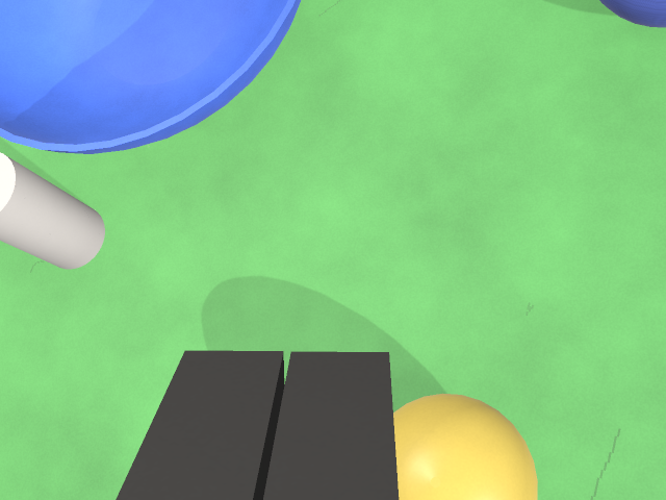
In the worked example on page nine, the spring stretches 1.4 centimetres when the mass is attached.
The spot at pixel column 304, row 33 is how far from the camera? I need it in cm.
Somewhere near 34.3 centimetres.
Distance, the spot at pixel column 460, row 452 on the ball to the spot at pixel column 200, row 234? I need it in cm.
My estimate is 15.8 centimetres.
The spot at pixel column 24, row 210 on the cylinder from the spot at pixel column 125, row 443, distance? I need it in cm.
Estimated: 10 centimetres.
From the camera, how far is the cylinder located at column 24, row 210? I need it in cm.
Roughly 29 centimetres from the viewpoint.
